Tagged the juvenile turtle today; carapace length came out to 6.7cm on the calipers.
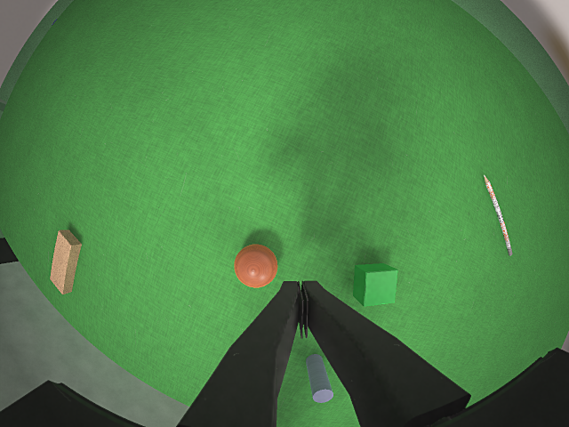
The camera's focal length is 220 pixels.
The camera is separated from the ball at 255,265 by 17cm.
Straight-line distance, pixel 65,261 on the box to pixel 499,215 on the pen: 57.7cm.
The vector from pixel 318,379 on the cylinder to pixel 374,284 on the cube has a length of 10.2cm.
